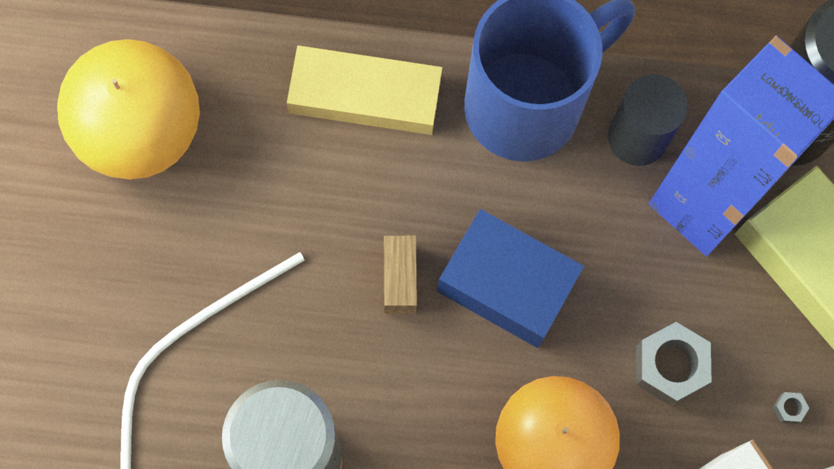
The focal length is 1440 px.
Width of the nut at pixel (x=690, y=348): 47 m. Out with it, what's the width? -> I think there's been a mix-up: it looks like 47 mm, not 47 m.
